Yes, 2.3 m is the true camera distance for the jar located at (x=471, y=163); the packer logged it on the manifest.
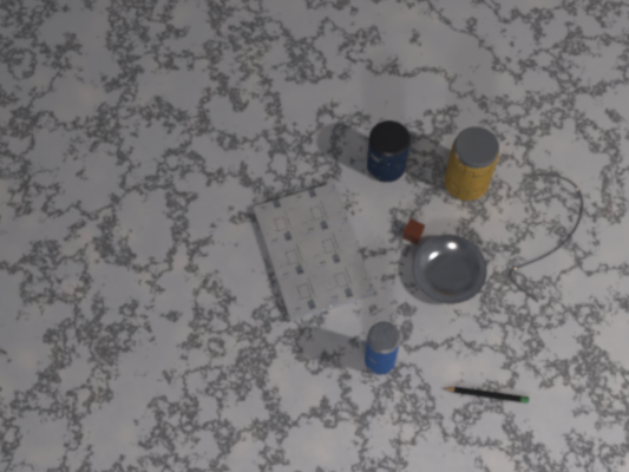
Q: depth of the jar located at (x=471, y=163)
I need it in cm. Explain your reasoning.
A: Depth ~ 230.0 cm, as given
No estimate is needed, so the answer is 230.0 cm.
